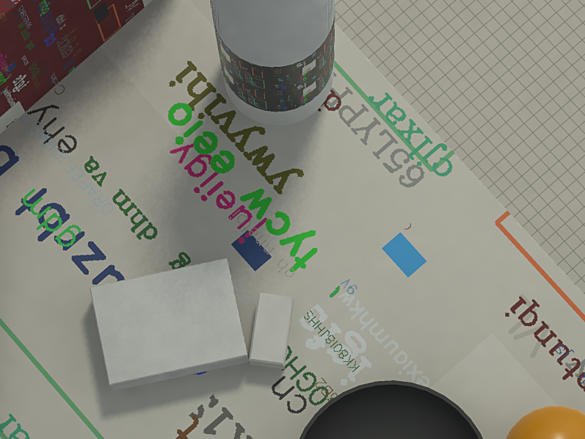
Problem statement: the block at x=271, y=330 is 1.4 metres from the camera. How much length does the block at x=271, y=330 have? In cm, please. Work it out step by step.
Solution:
Distance from the camera ≈ 140.0 cm (from the question)
Edges: (266, 366), (276, 295)
Size in pixels = √((276 − 266)² + (366 − 295)²) = 72 px
Focal length ≈ 1900 px
Actual size = distance from the camera × size in pixels / focal length = 140.0 × 72 / 1900 = 5.3 cm
